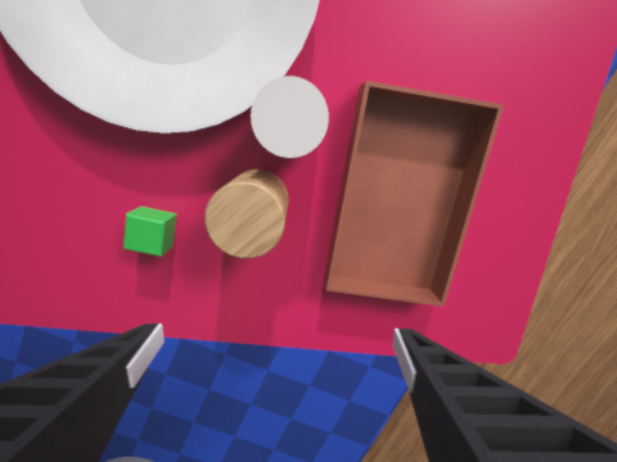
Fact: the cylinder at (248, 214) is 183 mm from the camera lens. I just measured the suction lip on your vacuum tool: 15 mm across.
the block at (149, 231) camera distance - 225 mm
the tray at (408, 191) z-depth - 243 mm
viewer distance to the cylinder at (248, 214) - 183 mm
